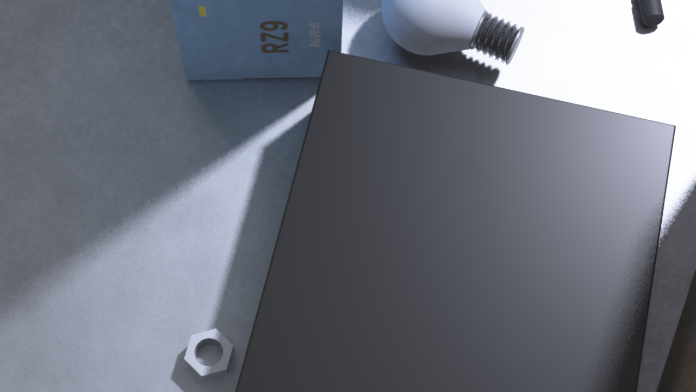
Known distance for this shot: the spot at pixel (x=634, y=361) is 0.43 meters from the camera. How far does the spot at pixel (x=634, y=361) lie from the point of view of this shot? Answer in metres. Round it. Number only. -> 0.43
